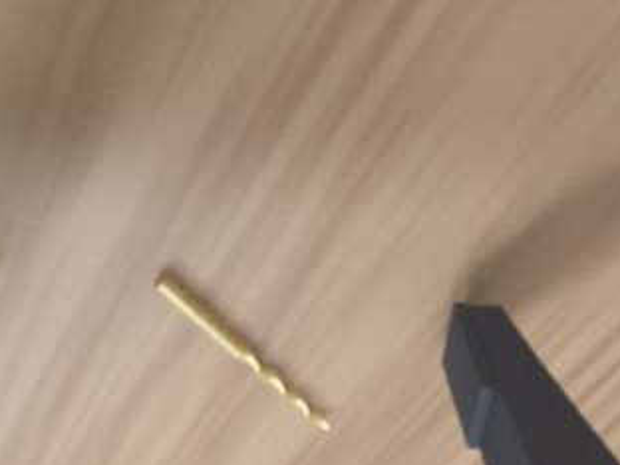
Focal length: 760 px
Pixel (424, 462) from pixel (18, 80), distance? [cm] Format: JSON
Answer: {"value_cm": 13}
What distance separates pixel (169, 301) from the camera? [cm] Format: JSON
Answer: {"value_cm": 15}
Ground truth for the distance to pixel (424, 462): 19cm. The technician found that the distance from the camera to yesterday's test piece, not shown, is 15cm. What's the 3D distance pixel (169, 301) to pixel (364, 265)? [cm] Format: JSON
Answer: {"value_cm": 4}
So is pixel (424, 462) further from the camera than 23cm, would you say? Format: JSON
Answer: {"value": false}
